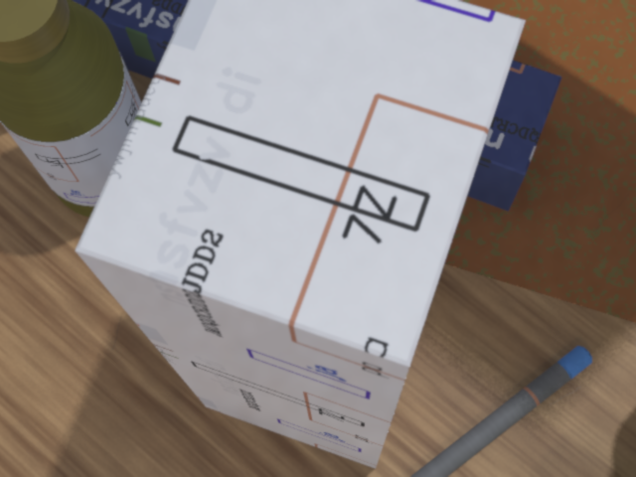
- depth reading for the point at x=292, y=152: 200 mm
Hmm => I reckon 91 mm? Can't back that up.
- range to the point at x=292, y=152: 200 mm
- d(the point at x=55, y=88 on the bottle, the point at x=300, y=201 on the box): 148 mm
